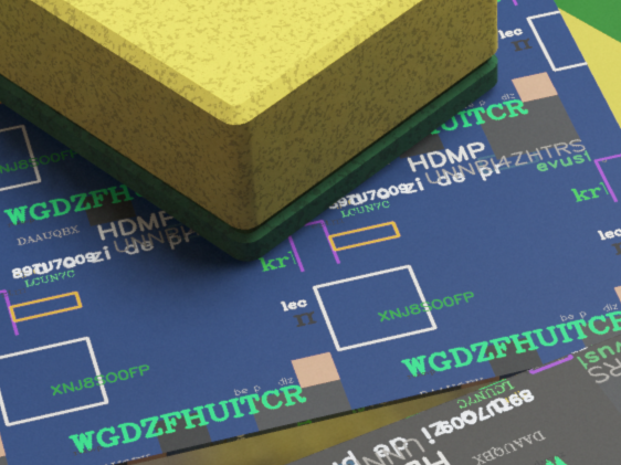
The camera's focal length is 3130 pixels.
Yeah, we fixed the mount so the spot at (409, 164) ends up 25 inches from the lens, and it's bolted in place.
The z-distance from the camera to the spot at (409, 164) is 25 inches.
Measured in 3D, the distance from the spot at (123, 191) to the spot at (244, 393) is 2.5 inches.
